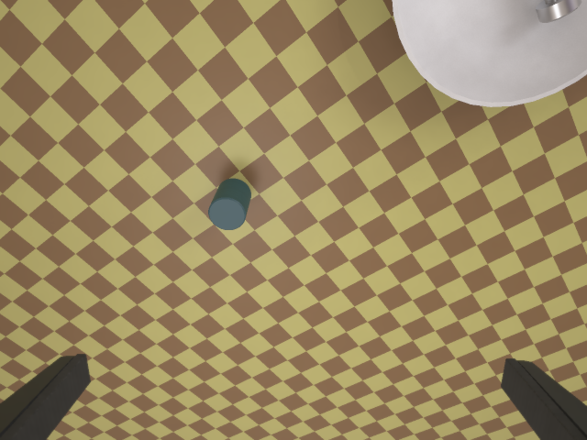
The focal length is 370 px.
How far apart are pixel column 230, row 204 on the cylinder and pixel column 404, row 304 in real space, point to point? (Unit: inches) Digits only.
8.5
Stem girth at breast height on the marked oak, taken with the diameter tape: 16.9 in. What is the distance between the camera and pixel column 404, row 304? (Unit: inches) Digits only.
15.3
